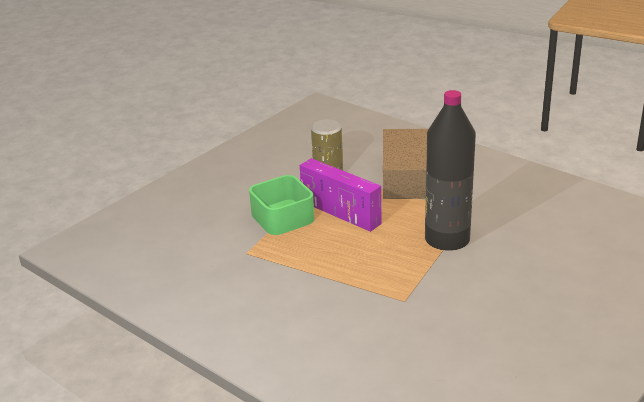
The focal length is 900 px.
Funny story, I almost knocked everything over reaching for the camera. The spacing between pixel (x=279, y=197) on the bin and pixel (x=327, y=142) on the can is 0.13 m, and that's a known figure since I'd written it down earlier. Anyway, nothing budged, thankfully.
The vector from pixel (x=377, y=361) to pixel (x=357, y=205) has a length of 0.34 m.
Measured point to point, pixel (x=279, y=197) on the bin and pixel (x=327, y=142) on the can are 0.13 m apart.
